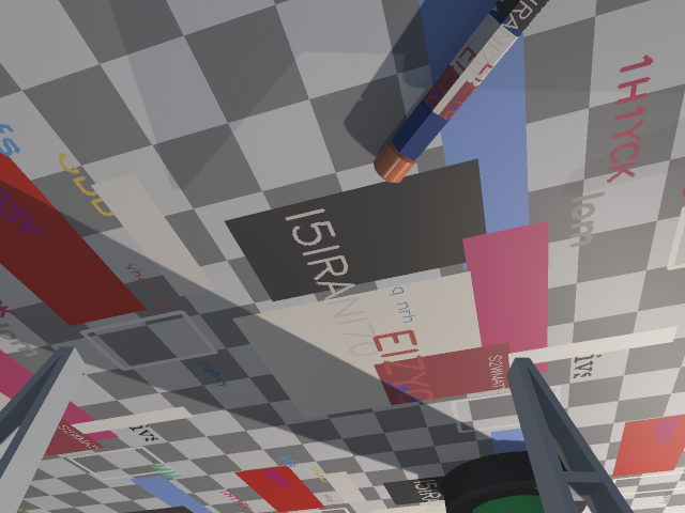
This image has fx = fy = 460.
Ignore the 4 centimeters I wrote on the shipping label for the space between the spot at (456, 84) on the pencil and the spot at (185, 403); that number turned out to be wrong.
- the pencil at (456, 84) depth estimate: 11.7 centimeters
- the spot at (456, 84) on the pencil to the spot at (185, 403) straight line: 20.8 centimeters
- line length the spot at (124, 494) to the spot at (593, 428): 31.5 centimeters
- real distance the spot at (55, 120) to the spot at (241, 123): 5.4 centimeters
